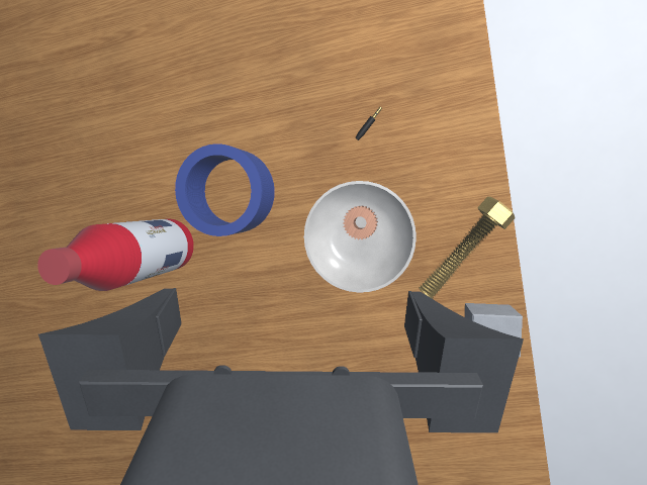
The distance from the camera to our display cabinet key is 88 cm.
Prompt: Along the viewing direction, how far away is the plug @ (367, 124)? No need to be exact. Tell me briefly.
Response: 45 cm or so.

